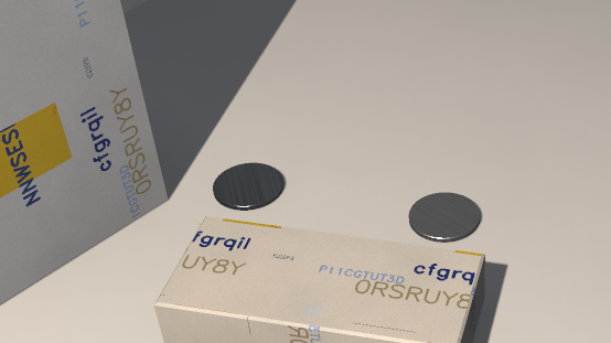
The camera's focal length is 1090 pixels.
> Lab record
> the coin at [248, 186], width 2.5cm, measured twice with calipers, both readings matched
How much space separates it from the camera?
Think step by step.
Real span ≈ 2.5 cm (given)
Edges: (213, 186), (282, 186)
Apparent span = 282 − 213 = 69 px
Distance = focal length × real span ÷ apparent span = 1090 × 2.5 ÷ 69 = 39.5 cm
